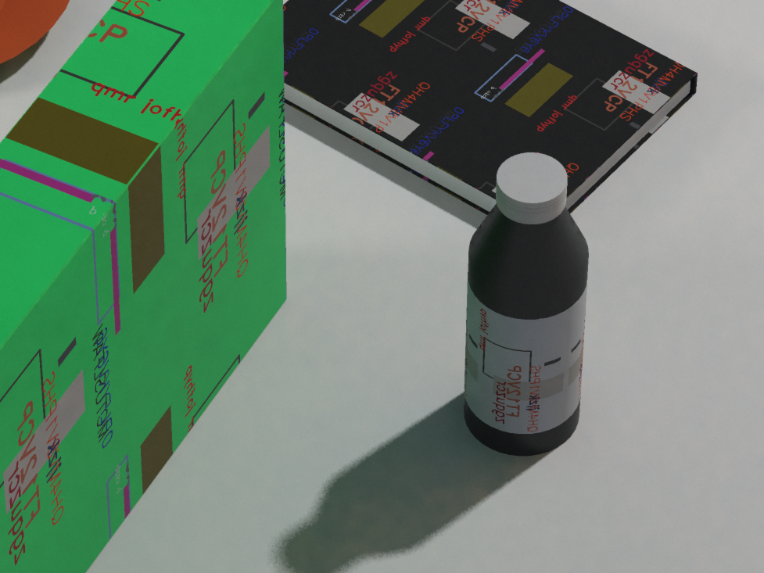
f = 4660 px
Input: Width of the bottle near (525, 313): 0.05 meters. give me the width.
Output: 0.05 meters wide.
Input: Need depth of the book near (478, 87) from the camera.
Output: That's 2.16 meters.
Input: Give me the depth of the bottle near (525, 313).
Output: The camera is 1.96 meters from the bottle near (525, 313).
